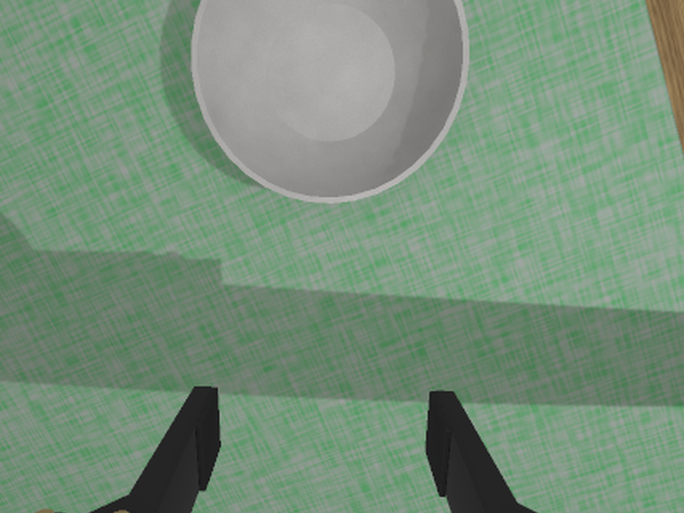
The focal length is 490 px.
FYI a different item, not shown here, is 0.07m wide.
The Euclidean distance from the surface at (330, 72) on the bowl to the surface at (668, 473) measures 0.34m.
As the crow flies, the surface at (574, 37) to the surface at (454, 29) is 0.08m.
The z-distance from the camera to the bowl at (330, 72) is 0.28m.
